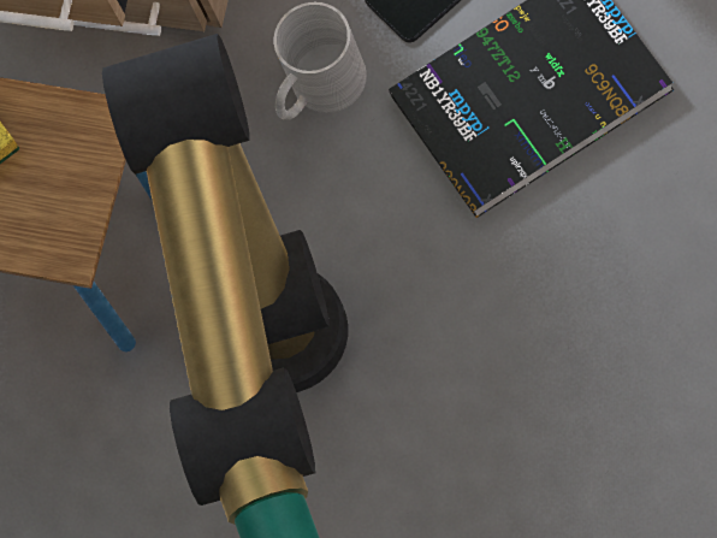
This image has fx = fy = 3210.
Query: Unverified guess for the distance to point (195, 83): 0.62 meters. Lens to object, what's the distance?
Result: The scene depth at point (195, 83) is 2.83 meters.
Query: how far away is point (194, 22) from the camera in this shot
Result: Along the camera's viewing axis, point (194, 22) is 3.38 meters out.
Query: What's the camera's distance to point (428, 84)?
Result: The distance from the camera to point (428, 84) is 3.33 meters.
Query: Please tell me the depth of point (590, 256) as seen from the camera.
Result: The camera is separated from point (590, 256) by 3.26 meters.
